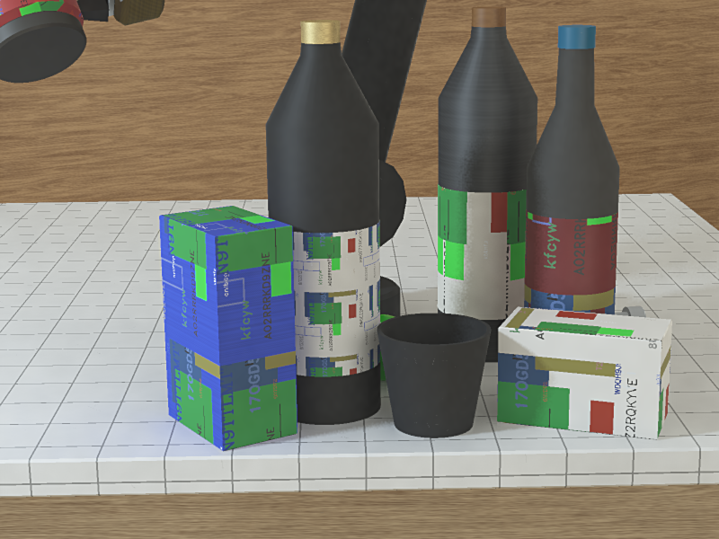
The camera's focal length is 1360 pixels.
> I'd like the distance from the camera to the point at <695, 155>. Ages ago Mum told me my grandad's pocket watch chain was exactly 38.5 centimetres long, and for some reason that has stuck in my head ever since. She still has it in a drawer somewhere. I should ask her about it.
Seen from the camera, the point at <695, 155> lies at a depth of 462.9 centimetres.
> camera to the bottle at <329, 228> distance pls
Seen from the camera, the bottle at <329, 228> lies at a depth of 103.5 centimetres.
